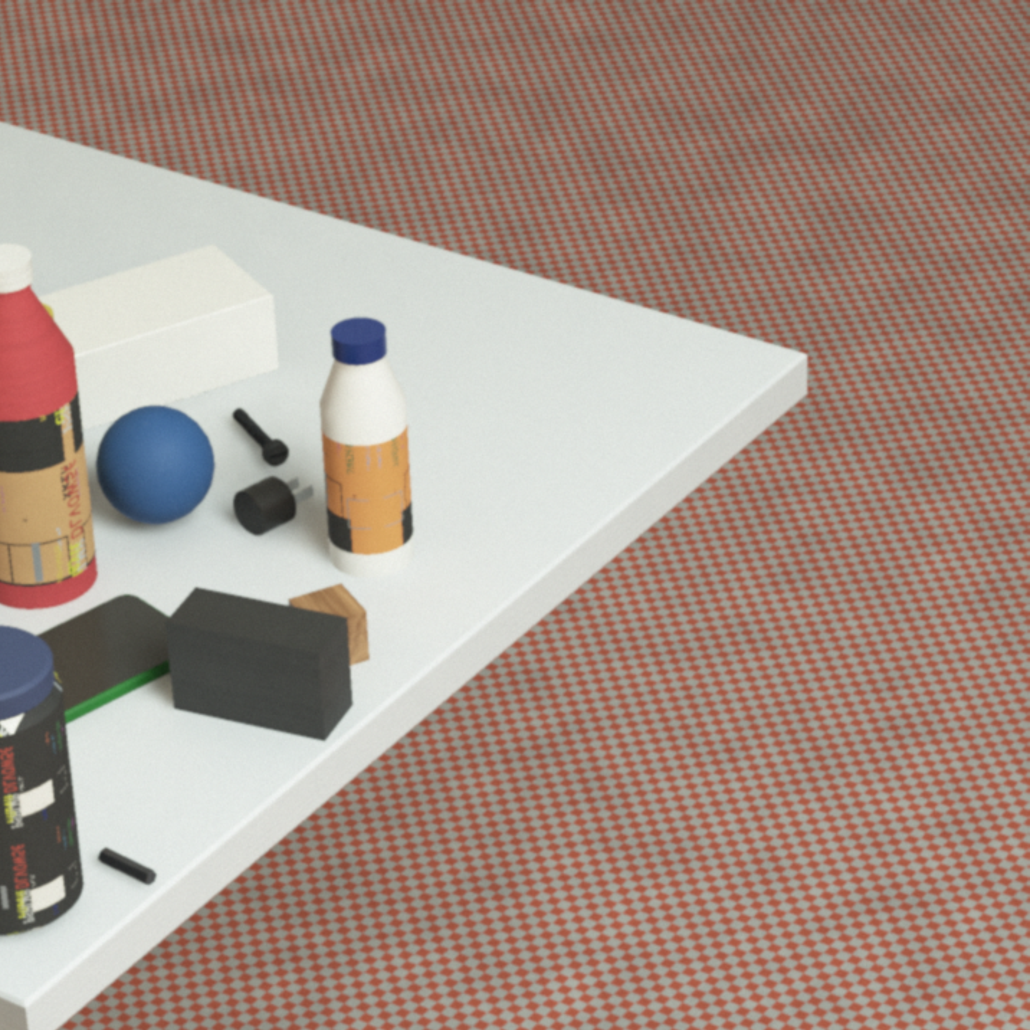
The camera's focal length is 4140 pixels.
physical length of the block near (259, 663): 0.1 m.
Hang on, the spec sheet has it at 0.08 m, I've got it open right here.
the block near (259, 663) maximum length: 0.08 m.
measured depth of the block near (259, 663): 1.77 m.
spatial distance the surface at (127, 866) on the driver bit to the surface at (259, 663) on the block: 0.12 m.
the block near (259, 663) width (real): 0.05 m.
